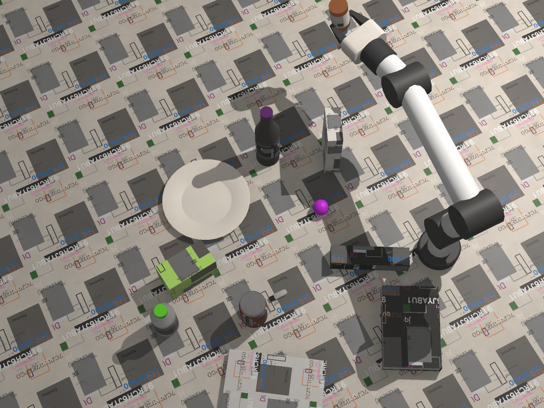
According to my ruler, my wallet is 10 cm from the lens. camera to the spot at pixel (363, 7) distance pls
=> 242 cm.
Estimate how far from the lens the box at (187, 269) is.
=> 205 cm.
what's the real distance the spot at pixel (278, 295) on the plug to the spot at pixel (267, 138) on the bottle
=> About 38 cm.
